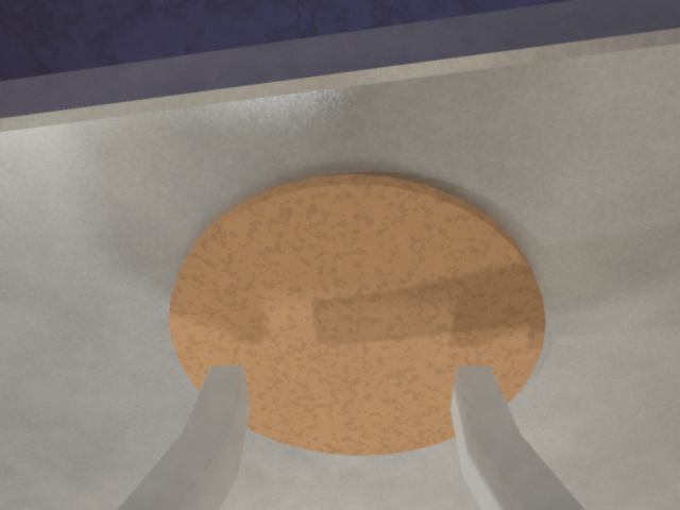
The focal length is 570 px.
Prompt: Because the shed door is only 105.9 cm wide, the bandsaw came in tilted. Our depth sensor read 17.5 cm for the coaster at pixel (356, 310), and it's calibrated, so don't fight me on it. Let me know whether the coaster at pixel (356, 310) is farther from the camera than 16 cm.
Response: yes

